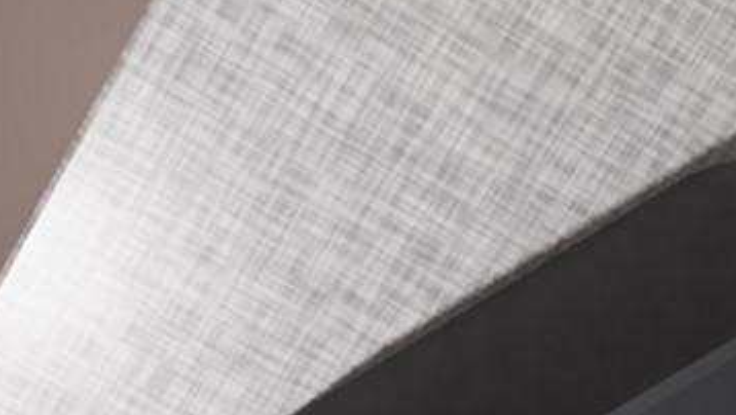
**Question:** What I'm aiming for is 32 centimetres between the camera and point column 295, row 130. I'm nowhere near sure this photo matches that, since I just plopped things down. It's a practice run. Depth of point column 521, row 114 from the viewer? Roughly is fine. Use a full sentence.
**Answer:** The camera is separated from point column 521, row 114 by 30 centimetres.

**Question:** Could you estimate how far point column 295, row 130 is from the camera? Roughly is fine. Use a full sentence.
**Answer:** The depth of point column 295, row 130 is 29 centimetres.

